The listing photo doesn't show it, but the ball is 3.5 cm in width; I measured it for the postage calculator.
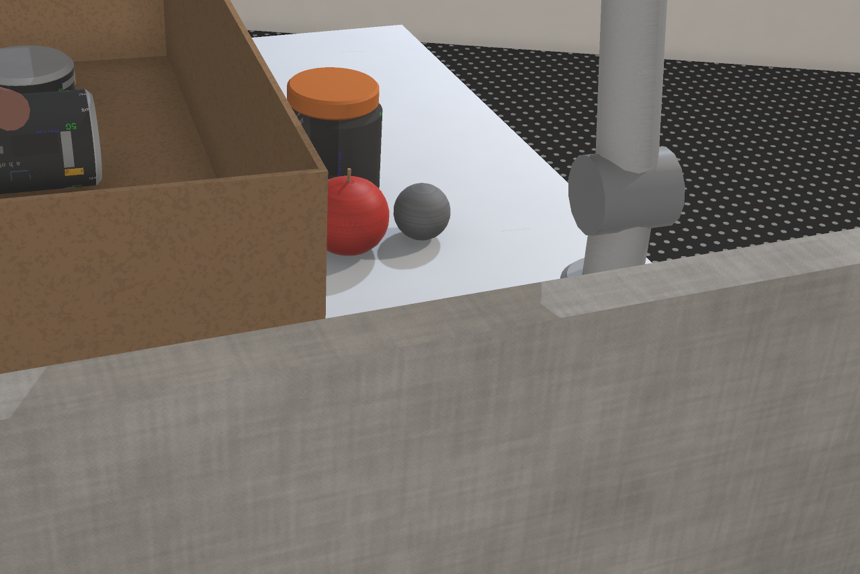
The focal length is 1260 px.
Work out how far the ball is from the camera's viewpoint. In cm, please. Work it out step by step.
Physical size = 3.5 cm (your figure)
Edges: (394, 211), (450, 211)
Size in the image = 450 - 394 = 56 px
Depth = focal length × physical size / size in the image = 1260 × 3.5 / 56 = 78.8 cm
